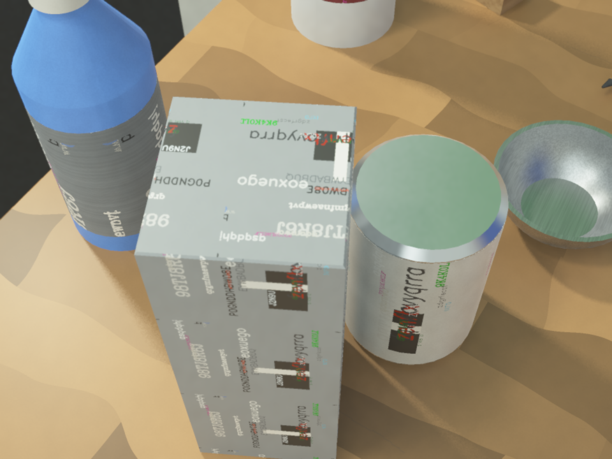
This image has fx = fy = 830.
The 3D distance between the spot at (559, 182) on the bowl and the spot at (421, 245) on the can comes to 19 centimeters.
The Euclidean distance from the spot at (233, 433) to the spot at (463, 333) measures 13.3 centimeters.
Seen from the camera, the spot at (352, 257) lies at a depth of 39.6 centimeters.
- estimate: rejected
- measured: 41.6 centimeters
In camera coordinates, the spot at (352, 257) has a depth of 41.6 centimeters.
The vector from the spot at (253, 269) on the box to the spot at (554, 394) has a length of 24.7 centimeters.
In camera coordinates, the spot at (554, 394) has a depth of 45.9 centimeters.
